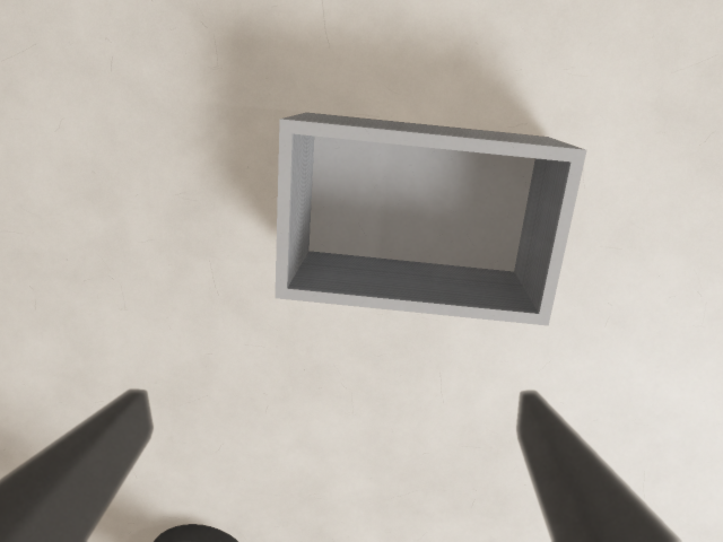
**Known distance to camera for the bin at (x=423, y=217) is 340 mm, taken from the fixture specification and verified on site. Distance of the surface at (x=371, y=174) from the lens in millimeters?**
334

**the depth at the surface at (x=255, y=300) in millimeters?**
372

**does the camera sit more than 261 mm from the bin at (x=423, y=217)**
Yes.

